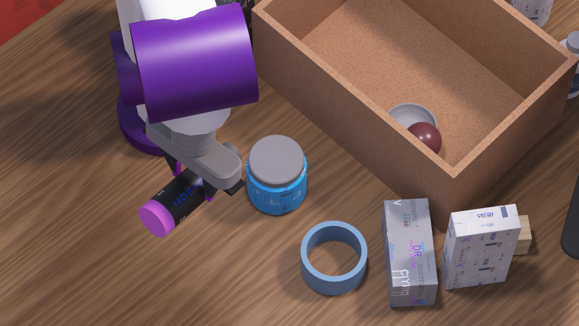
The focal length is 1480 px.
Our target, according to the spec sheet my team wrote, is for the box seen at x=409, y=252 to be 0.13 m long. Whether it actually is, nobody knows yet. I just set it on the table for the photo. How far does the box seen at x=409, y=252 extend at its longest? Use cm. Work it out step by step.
Distance: about 203.3 cm
Edges: (404, 199), (414, 305)
Size in the image = sqrt((414 - 404)^2 + (305 - 199)^2) = 106 px
Real size = distance * size in the image / focal length = 203.3 * 106 / 1480 = 14.6 cm
